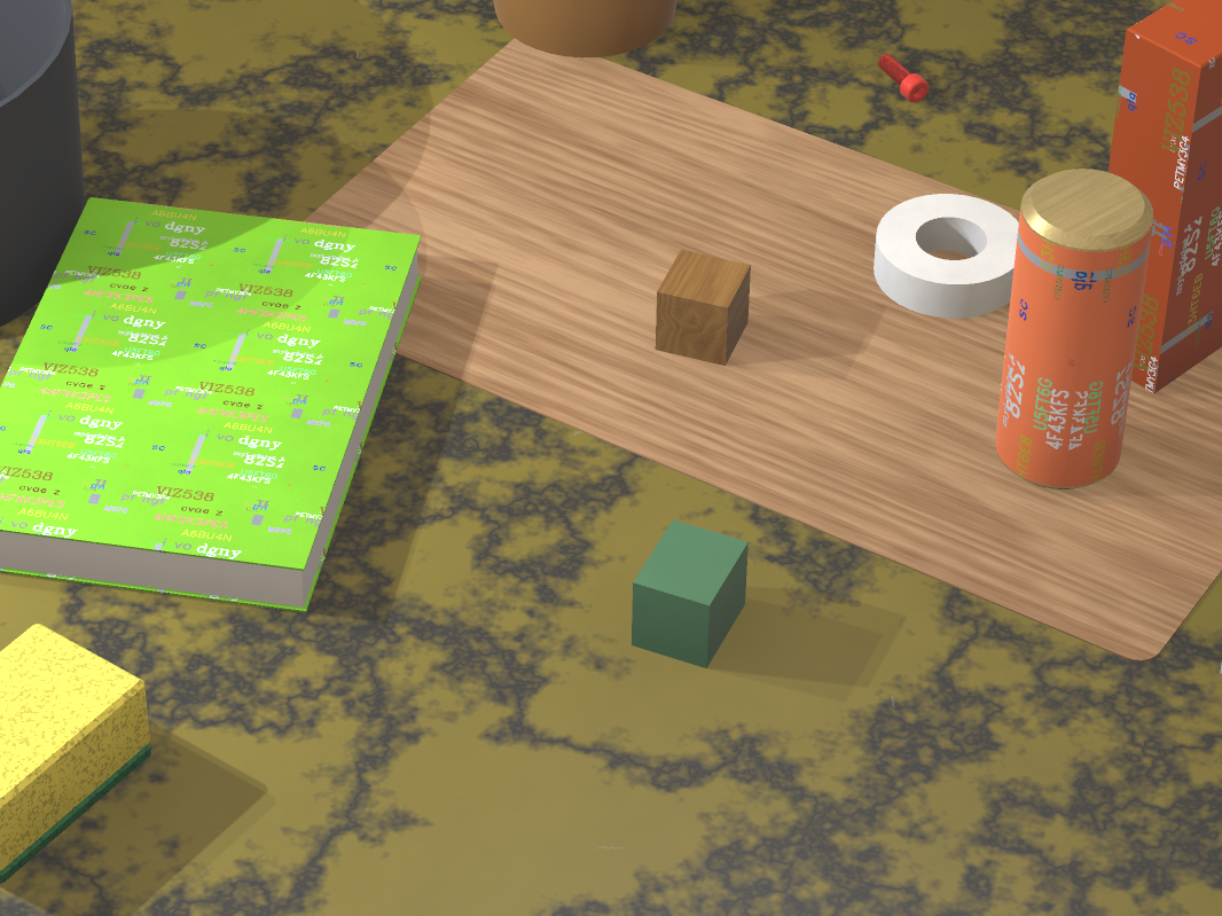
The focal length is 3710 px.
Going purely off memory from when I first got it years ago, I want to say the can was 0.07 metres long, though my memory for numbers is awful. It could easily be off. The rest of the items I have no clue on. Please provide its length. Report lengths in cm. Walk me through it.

Depth ≈ 152.7 cm
Endpoints: (1056, 489), (1091, 170)
Span in pixels = √((1091 − 1056)² + (489 − 170)²) = 321 px
Real span = depth × span in pixels / focal length = 152.7 × 321 / 3710 = 13.2 cm
